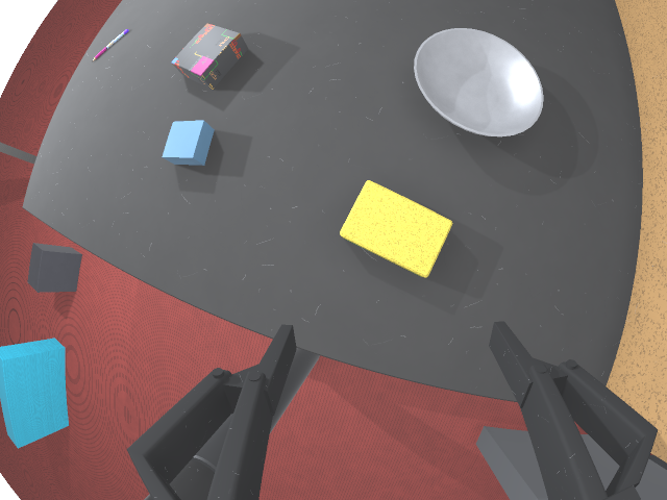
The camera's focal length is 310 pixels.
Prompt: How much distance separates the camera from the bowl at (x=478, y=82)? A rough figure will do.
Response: About 0.33 m

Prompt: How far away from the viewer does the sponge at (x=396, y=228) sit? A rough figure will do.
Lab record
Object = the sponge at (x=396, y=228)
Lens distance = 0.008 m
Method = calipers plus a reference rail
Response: I think there's been a mix-up: it looks like 0.31 m, not 0.008 m.

